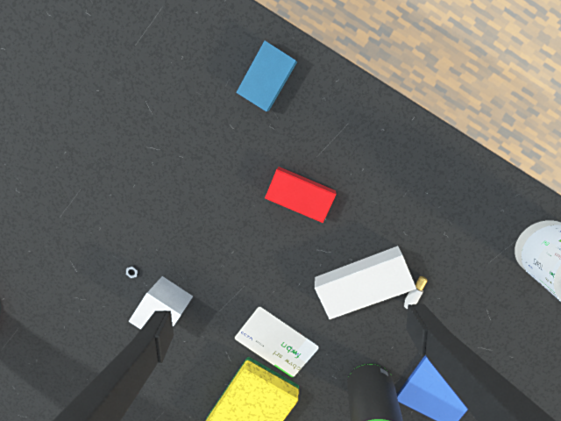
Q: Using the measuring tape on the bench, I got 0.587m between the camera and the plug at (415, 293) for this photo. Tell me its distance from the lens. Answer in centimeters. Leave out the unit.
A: 58.7
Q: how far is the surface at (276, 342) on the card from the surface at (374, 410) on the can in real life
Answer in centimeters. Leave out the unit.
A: 17.8
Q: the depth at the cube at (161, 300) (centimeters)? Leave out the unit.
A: 59.1
